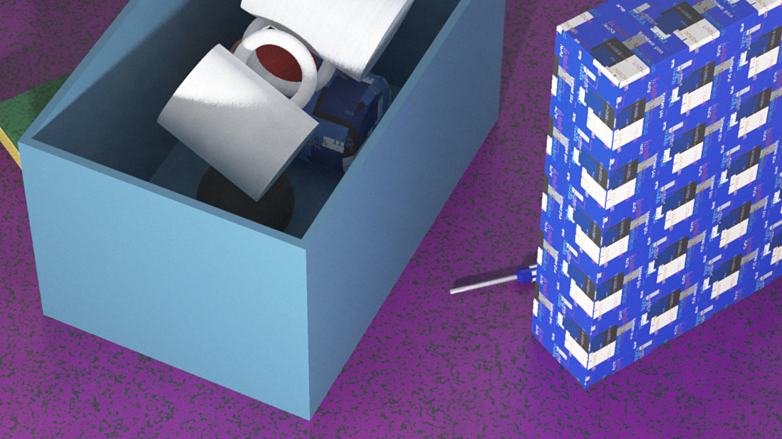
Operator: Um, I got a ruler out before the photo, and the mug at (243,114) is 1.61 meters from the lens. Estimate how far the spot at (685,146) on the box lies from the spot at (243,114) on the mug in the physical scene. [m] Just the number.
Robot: 0.3
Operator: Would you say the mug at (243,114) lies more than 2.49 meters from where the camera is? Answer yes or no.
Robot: no
